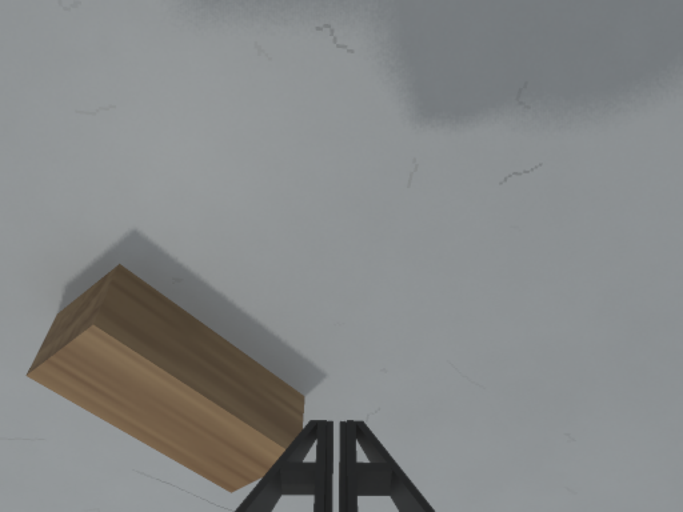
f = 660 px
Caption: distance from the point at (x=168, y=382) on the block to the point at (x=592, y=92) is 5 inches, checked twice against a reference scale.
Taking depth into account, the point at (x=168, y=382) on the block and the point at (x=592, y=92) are 5 inches apart.
